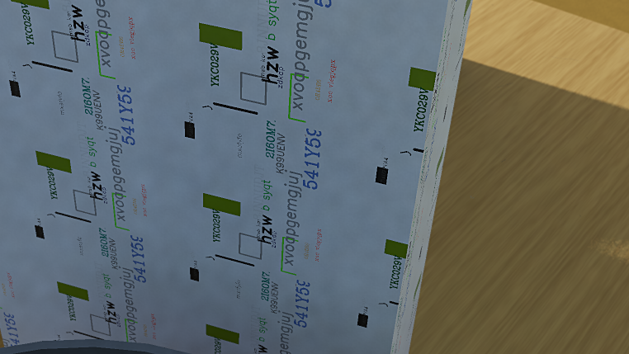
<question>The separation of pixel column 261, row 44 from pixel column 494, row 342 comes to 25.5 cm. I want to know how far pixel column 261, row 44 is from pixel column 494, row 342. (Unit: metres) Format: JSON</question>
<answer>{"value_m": 0.255}</answer>
